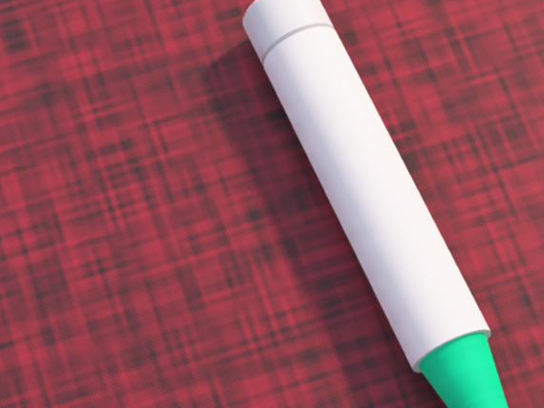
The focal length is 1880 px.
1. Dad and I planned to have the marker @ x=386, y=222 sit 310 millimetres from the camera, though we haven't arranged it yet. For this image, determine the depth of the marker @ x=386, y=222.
Around 363 millimetres
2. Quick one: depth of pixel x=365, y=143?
Around 369 millimetres
